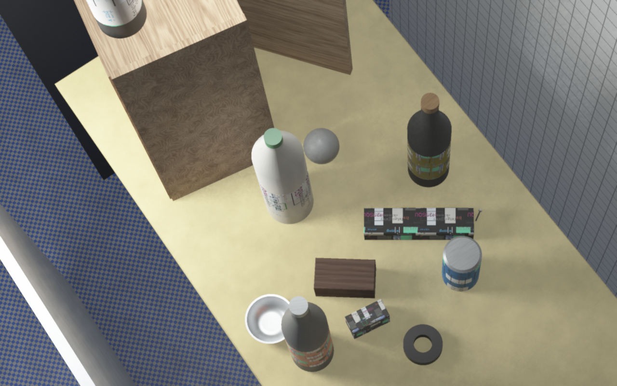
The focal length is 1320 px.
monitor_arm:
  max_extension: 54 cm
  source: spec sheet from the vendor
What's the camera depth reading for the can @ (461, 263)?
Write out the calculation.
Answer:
Real span: about 6.3 cm
Opposite edges: (442, 262), (480, 265)
Span in pixels = sqrt((480 - 442)^2 + (265 - 262)^2) = 38 px
Distance = focal length * real span / span in pixels = 1320 * 6.3 / 38 = 218.8 cm
